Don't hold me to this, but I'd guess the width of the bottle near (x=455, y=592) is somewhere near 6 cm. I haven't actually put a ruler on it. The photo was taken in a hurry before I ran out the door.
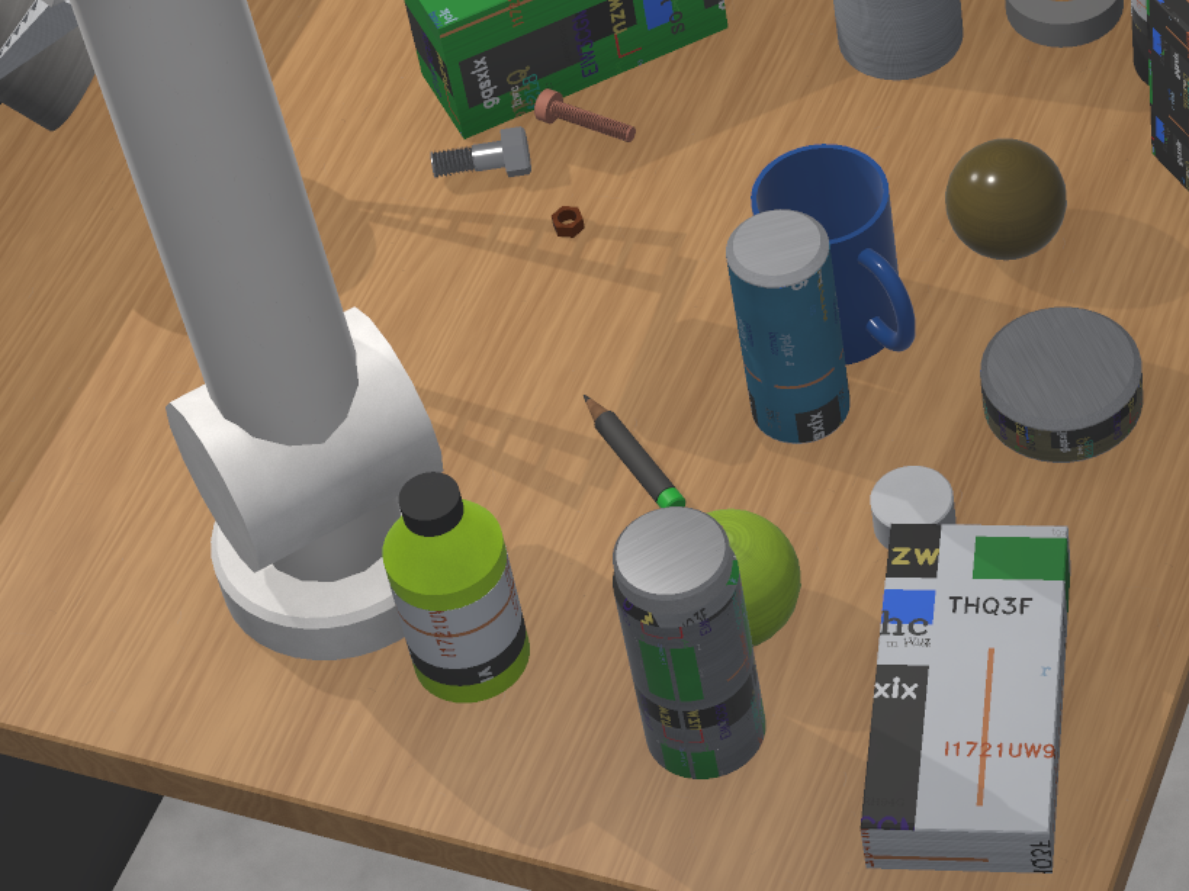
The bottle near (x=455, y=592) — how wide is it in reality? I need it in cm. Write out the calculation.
Depth ≈ 185.4 cm
Endpoints: (394, 601), (511, 572)
Apparent size = √((511 - 394)² + (601 - 572)²) = 121 px
Focal length ≈ 3770 px
Actual size = depth × apparent size / focal length = 185.4 × 121 / 3770 = 6.0 cm
